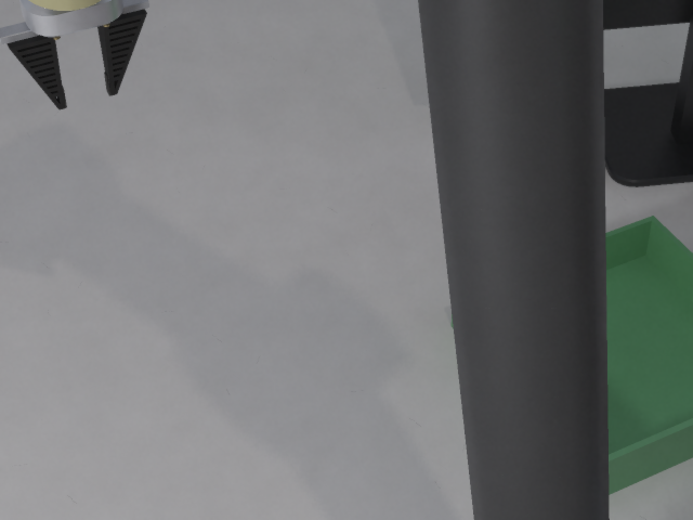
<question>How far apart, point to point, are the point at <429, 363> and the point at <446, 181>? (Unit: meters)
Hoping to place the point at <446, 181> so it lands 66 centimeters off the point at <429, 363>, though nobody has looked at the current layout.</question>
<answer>0.601 m</answer>
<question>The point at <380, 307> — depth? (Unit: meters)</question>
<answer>1.178 m</answer>
